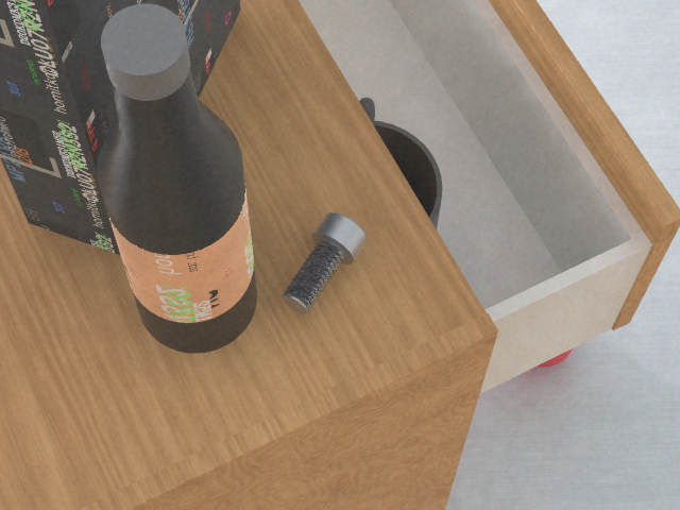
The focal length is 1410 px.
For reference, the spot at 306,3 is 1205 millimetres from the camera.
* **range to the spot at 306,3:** 1205 millimetres
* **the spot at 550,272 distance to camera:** 1101 millimetres
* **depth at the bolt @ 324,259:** 860 millimetres
